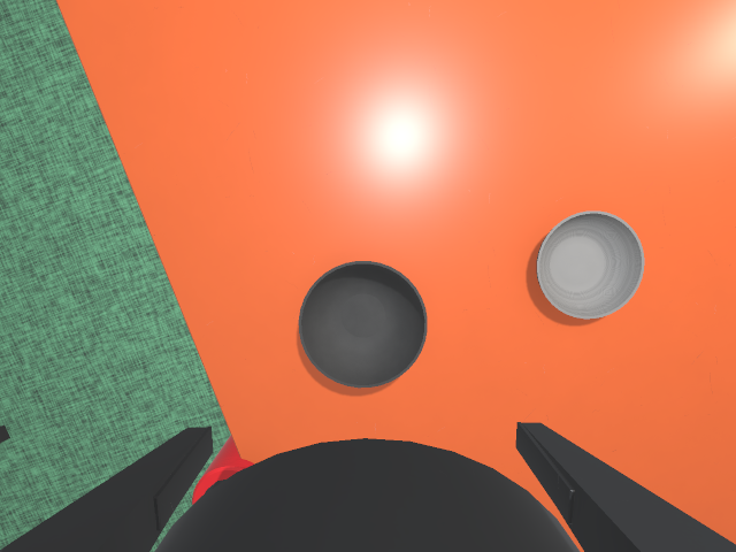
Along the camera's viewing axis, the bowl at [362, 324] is 44cm out.
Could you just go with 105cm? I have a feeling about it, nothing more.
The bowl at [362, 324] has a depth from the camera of 44cm.
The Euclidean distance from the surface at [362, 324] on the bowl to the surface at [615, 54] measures 43cm.
